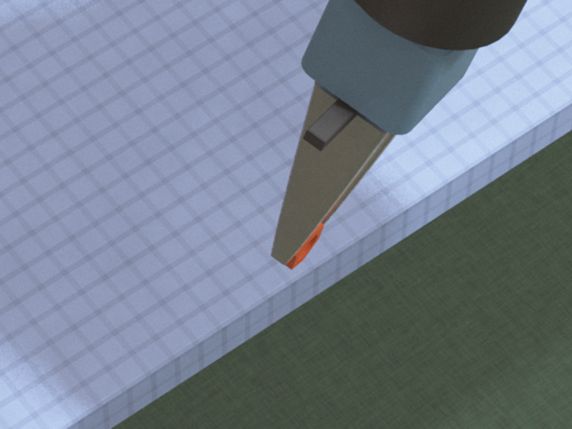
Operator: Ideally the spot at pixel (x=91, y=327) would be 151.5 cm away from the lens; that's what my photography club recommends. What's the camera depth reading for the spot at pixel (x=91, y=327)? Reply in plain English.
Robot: 120.9 cm.
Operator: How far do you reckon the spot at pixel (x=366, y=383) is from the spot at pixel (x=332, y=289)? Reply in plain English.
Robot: Straight line: 9 cm.
